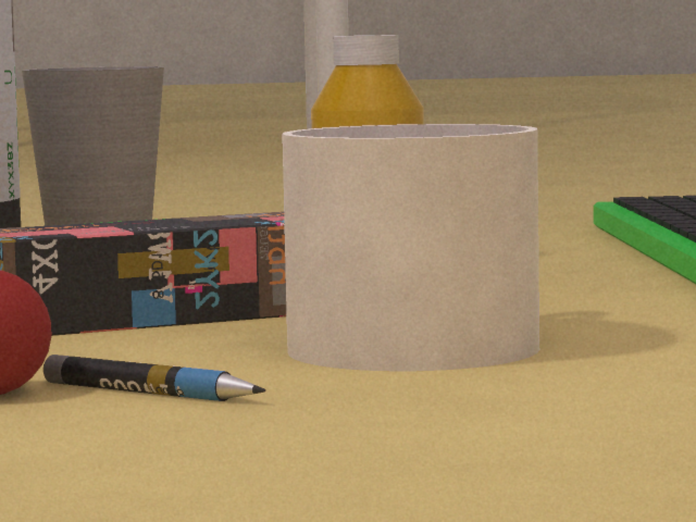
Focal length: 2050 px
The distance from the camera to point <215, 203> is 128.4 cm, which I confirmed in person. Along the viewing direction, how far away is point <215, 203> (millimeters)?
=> 1284 millimetres.
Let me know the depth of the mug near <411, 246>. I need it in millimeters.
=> 651 millimetres.
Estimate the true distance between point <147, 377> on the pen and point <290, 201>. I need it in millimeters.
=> 90 millimetres.
